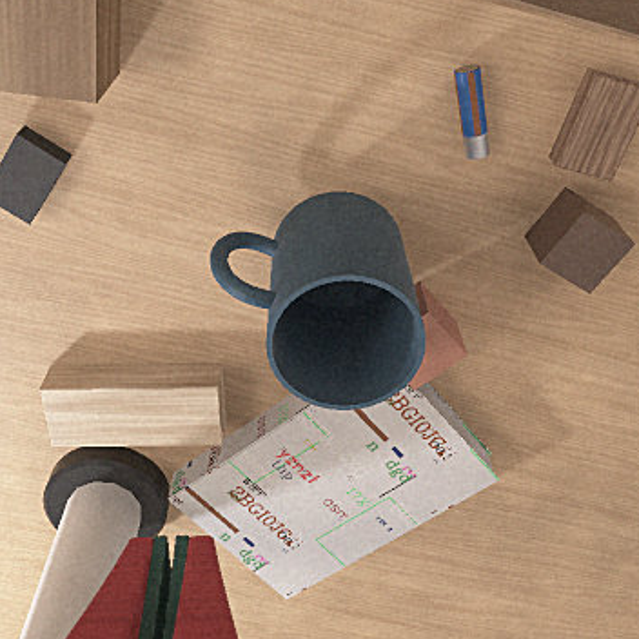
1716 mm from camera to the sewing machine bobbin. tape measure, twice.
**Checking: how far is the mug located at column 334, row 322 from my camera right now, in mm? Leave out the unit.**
511

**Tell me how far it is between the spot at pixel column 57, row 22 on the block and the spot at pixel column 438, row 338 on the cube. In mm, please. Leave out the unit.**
272

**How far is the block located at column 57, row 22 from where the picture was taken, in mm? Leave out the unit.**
379

